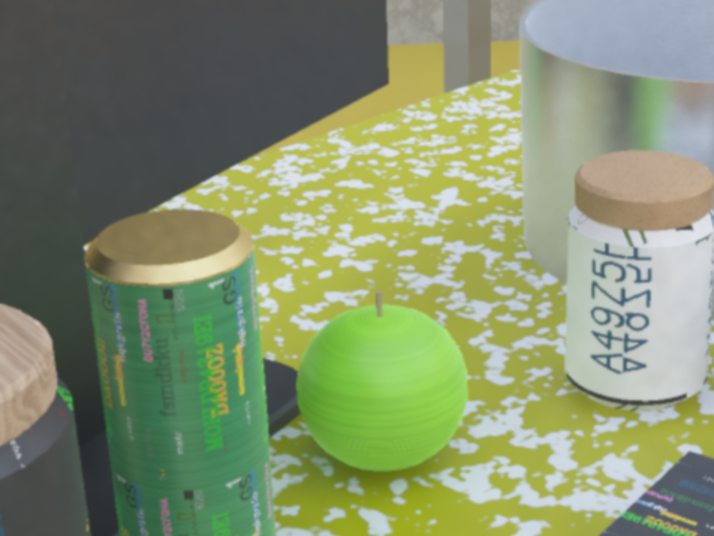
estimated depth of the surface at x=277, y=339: 69.6 centimeters
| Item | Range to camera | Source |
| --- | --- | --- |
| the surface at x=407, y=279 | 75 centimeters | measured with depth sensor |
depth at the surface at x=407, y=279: 75 centimeters
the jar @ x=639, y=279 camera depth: 59.1 centimeters
